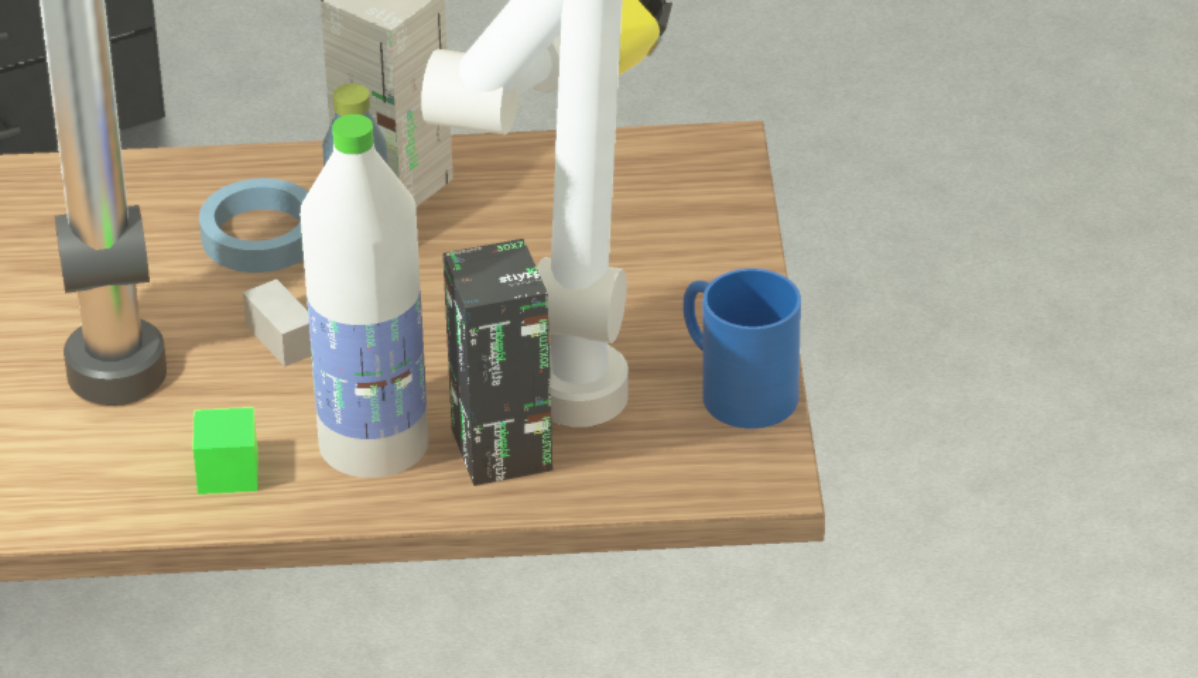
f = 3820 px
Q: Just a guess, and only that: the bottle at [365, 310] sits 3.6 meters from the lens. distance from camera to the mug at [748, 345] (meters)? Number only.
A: 3.01
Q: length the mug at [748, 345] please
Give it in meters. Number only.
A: 0.13
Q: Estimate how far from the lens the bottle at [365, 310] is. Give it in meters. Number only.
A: 2.91
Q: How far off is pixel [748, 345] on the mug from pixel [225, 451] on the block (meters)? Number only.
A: 0.42
